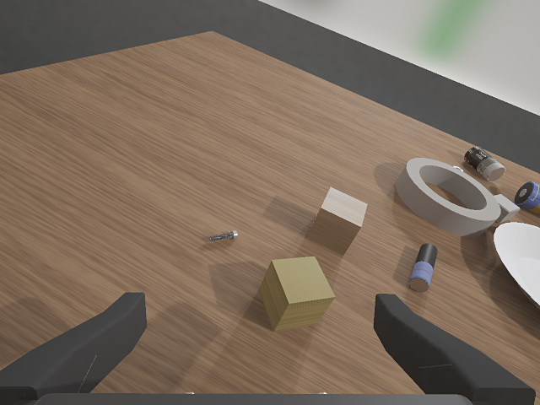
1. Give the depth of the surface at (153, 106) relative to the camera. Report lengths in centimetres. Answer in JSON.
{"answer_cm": 36.9}
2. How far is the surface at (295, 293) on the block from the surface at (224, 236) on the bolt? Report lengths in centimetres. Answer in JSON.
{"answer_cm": 7.7}
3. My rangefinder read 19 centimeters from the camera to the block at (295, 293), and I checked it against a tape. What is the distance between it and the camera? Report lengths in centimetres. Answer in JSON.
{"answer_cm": 19}
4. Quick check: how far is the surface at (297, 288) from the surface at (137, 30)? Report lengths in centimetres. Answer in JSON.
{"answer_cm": 265.9}
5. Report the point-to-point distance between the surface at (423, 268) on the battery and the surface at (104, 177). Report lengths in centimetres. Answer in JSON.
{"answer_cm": 25.5}
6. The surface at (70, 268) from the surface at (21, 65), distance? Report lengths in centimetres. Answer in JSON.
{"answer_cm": 186.2}
